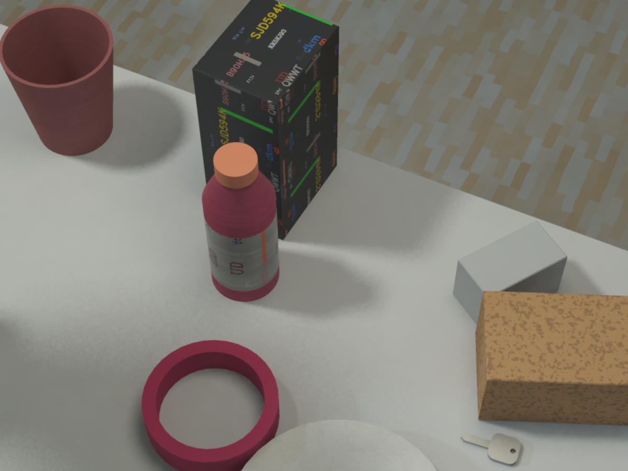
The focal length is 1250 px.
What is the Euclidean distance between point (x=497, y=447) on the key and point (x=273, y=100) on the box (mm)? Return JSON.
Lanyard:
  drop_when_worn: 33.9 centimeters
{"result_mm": 286}
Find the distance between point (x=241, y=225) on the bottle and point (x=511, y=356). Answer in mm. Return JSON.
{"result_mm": 205}
